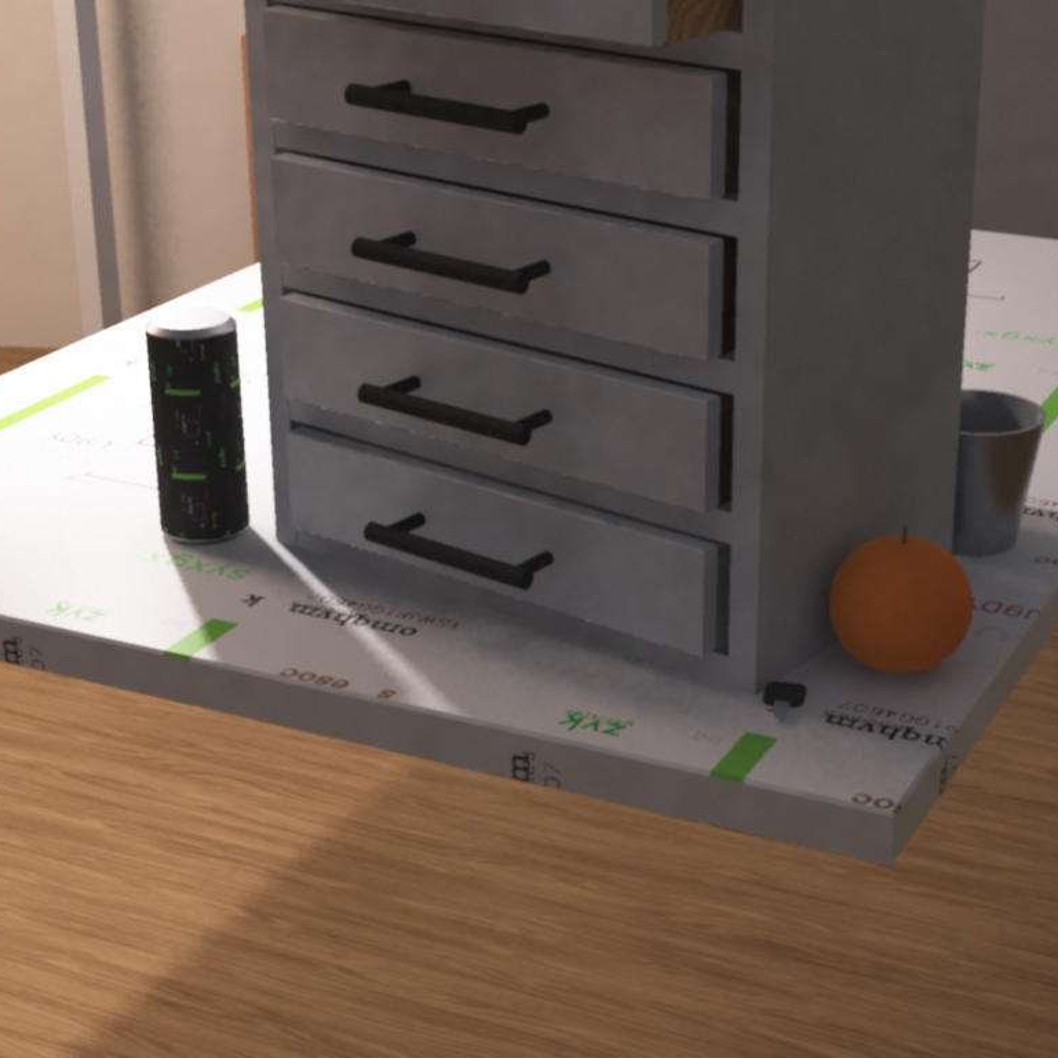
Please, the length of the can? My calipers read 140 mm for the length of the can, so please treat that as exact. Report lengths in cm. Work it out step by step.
Actual size = 14.0 cm (given)
There's nothing to calculate: the length is 14.0 cm.
